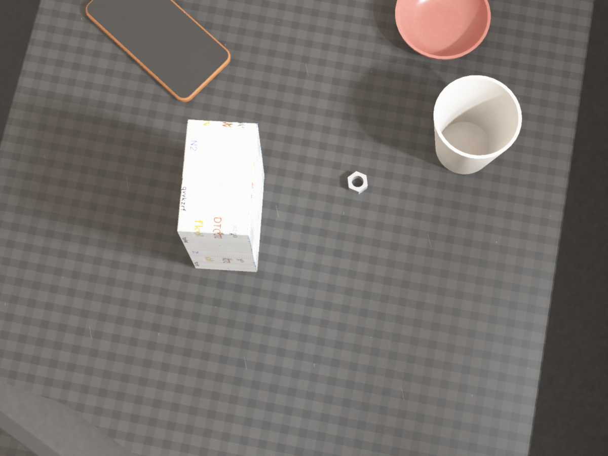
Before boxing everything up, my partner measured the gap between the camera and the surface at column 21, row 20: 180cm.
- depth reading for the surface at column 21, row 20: 180cm
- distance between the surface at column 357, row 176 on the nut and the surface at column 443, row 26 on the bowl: 19.2cm
